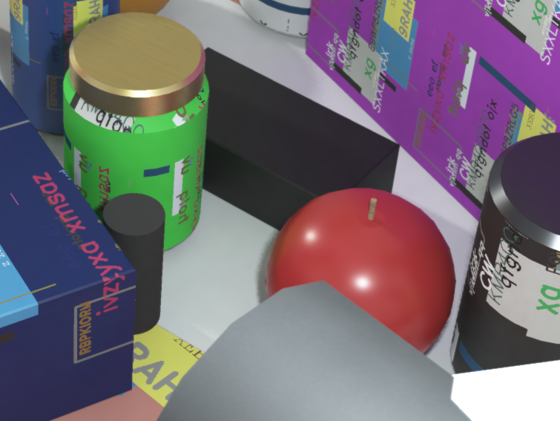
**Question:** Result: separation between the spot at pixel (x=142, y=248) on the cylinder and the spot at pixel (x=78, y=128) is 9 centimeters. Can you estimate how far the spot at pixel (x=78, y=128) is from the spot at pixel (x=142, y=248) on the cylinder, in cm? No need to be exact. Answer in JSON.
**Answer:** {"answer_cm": 9}

